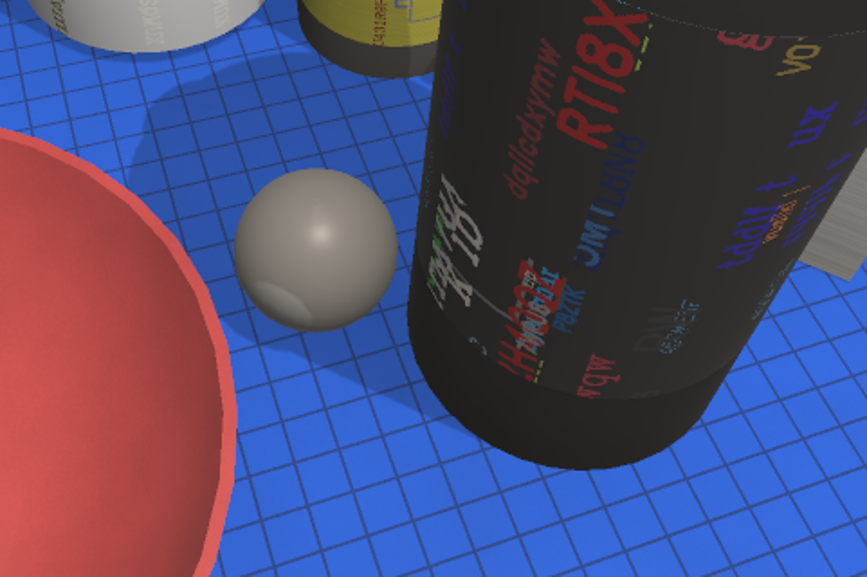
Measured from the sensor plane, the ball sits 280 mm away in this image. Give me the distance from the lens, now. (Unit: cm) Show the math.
Distance from the camera = 28.0 cm (as stated)
So the depth is 28.0 cm.
